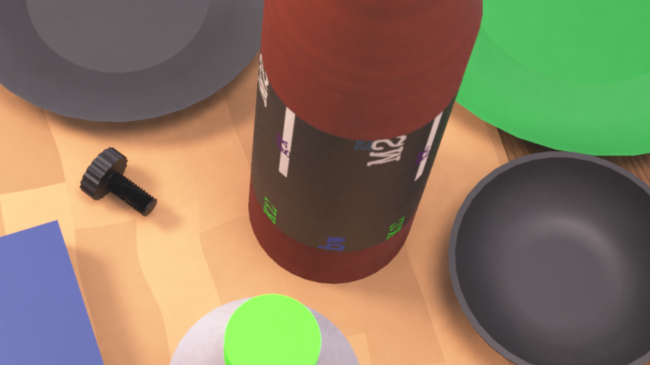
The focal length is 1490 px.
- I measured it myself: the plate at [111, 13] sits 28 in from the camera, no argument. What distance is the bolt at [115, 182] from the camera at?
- 26.1 in
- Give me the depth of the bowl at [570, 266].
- 26.6 in
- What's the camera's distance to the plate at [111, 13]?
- 28 in
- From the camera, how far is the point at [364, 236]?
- 24.4 in
